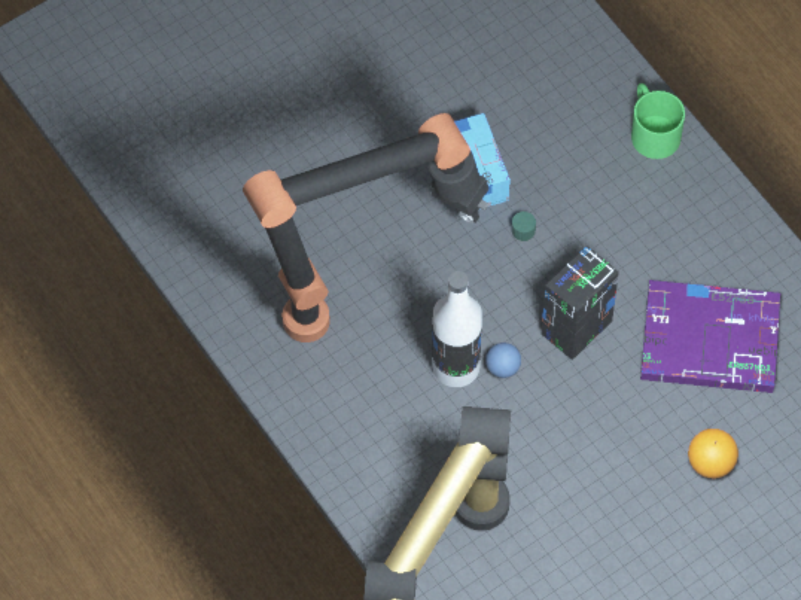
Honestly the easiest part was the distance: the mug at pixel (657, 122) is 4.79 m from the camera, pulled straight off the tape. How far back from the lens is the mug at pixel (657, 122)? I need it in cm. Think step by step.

Depth ≈ 479.0 cm (your figure)
No estimate is needed, so the answer is 479.0 cm.
